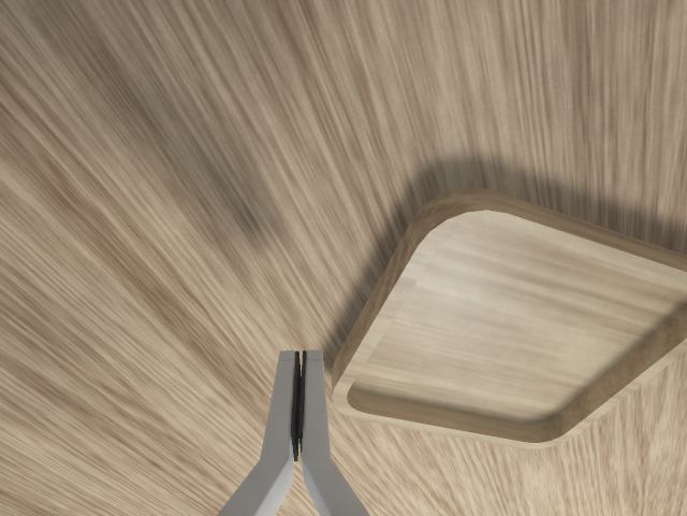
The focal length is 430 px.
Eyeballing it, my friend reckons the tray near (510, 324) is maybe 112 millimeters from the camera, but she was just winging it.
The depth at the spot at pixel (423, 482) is 240 millimeters.
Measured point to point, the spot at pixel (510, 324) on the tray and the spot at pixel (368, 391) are 64 millimeters apart.
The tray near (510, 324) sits 157 millimeters from the camera.
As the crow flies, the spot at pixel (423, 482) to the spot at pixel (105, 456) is 165 millimeters.
